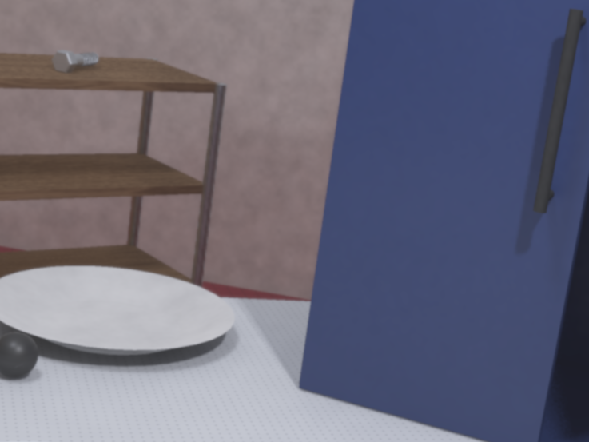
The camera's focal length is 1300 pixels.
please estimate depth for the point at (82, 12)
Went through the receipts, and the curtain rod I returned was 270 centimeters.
Roughly 371.6 centimeters.
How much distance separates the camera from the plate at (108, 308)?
Roughly 134.6 centimeters.
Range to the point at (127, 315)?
Roughly 133.4 centimeters.
